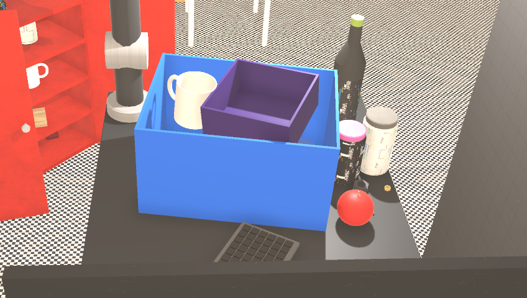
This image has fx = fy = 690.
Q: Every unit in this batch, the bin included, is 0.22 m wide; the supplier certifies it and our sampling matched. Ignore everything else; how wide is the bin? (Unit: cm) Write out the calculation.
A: Real span = 22.0 cm, as given
So the width is 22.0 cm.
